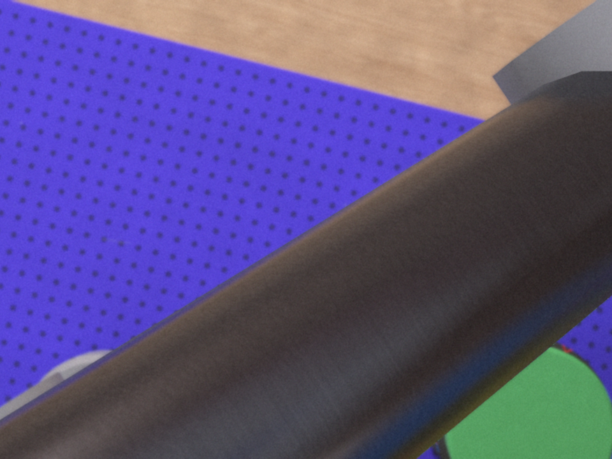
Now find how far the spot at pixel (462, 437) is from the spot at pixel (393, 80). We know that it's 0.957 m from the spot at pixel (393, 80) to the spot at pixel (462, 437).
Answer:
0.957 m
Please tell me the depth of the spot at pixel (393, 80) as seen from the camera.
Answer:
1.384 m
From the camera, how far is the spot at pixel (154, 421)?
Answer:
0.155 m
